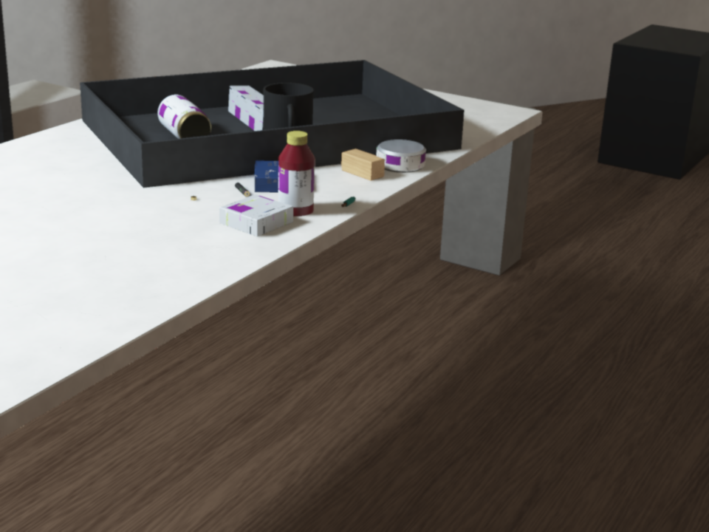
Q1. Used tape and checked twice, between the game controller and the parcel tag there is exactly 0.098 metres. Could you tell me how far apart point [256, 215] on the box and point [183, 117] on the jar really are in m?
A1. 0.41

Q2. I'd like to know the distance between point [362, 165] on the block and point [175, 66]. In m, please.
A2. 3.07

